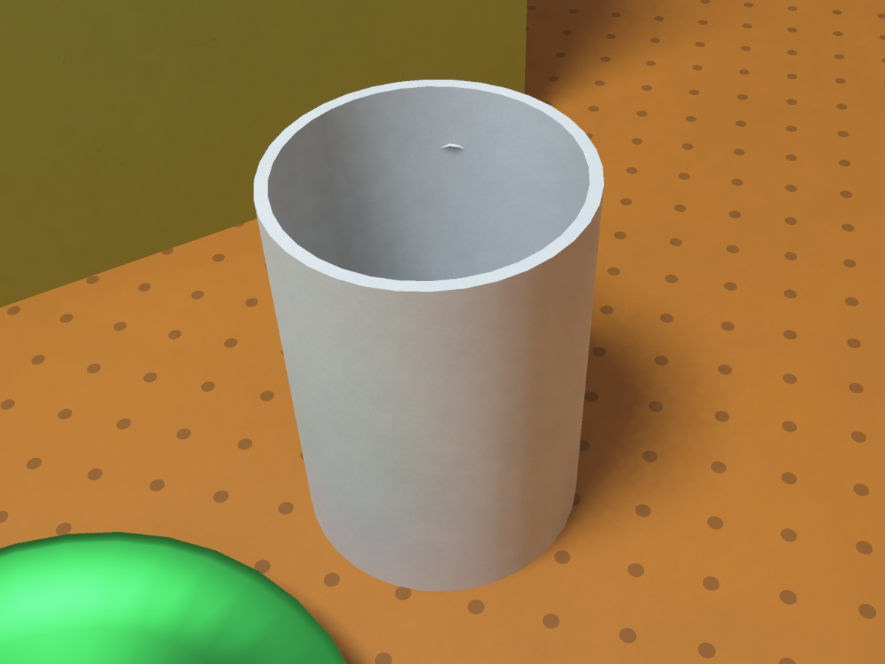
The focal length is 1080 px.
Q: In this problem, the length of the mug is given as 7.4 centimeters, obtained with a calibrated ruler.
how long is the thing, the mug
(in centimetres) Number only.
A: 7.4
